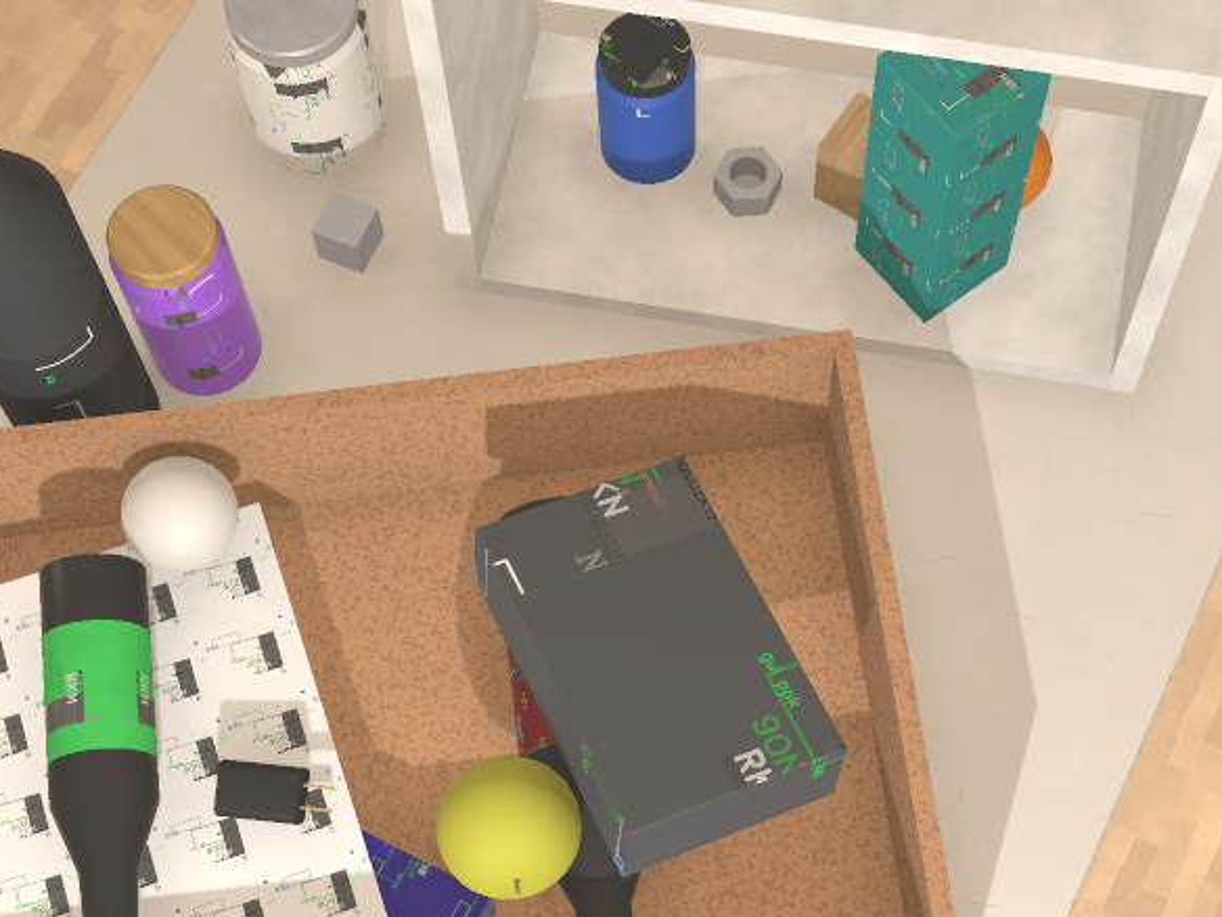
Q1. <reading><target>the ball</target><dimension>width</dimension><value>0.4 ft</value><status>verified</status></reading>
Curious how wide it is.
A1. 0.4 ft

